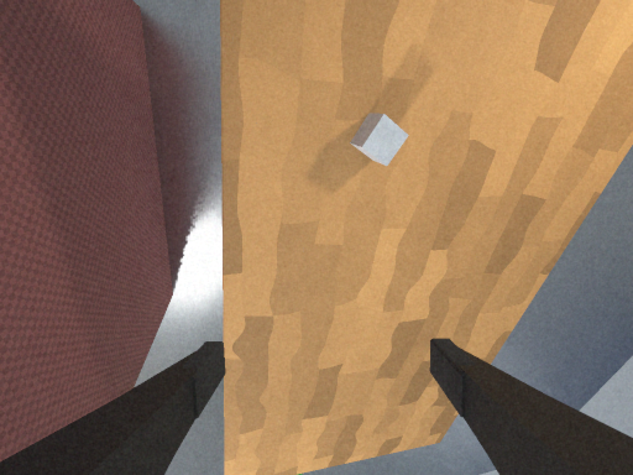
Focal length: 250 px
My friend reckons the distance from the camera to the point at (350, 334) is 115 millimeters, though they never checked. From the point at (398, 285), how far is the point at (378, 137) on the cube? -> Around 279 millimeters.
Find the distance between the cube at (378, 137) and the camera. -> Around 290 millimeters.
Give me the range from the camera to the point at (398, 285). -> Around 463 millimeters.
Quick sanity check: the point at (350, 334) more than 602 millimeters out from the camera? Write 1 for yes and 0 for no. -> 0
